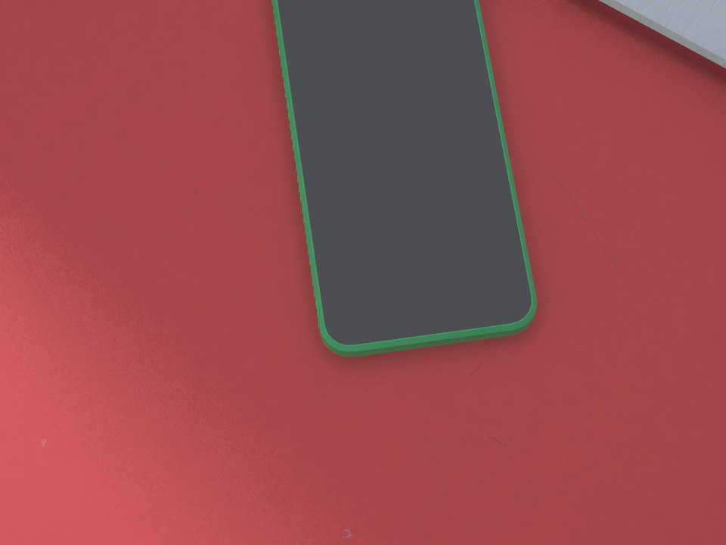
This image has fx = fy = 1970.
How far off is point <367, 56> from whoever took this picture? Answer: around 729 mm
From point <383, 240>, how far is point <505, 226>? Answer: around 44 mm
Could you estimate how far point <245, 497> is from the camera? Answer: around 670 mm
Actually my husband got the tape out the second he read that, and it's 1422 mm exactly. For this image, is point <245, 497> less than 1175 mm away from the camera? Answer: no
